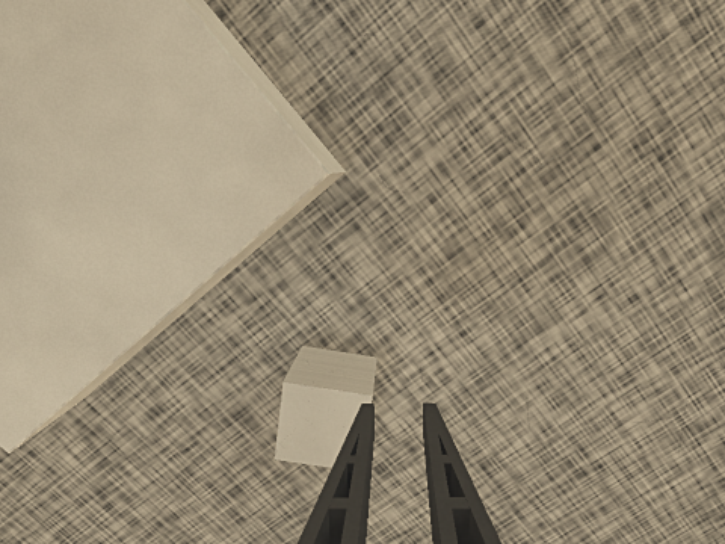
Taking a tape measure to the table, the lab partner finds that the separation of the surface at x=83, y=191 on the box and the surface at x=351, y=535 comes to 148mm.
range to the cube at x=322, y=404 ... 186mm
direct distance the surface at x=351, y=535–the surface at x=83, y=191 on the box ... 148mm
